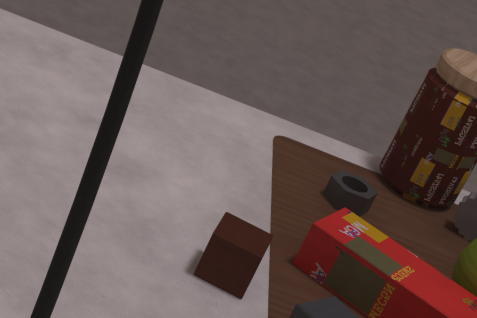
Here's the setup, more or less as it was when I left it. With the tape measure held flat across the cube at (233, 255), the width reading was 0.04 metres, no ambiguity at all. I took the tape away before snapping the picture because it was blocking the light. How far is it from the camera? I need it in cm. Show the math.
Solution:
Physical span ≈ 4.0 cm (your figure)
Edges: (208, 242), (257, 267)
Span in pixels = √((257 − 208)² + (267 − 242)²) = 55 px
Focal length ≈ 1360 px
Depth = focal length × physical span / span in pixels = 1360 × 4.0 / 55 = 98.9 cm
